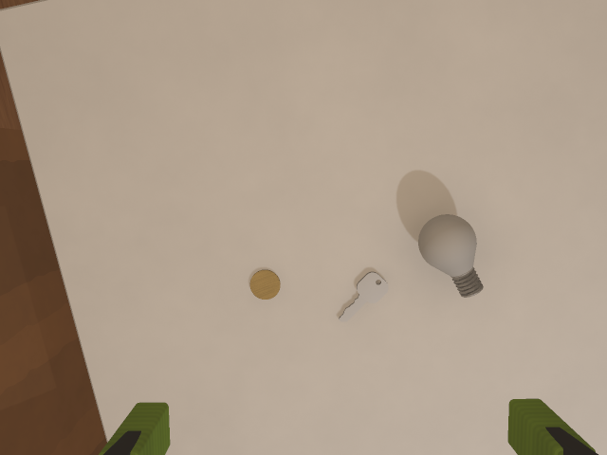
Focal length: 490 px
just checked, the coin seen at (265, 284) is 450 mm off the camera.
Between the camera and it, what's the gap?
450 mm
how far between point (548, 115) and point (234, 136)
277 mm
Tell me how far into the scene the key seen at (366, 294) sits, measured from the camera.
447 mm
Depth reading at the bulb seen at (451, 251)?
396 mm
